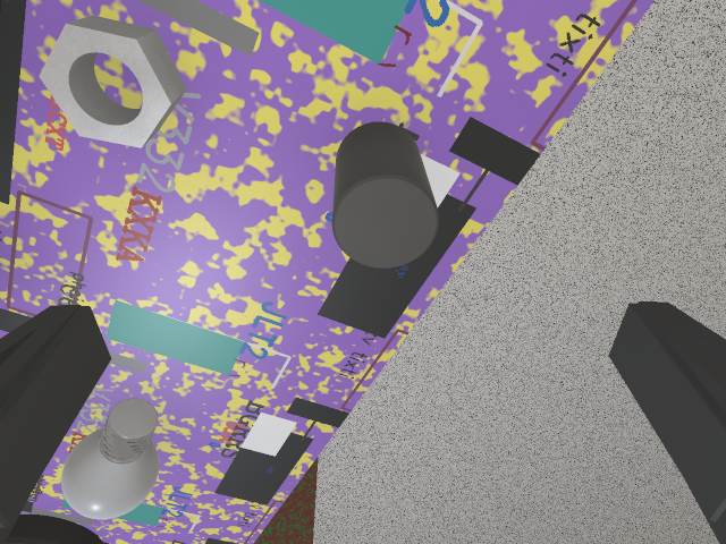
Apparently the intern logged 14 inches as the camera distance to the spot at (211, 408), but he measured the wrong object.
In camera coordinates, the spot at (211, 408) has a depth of 11.8 inches.
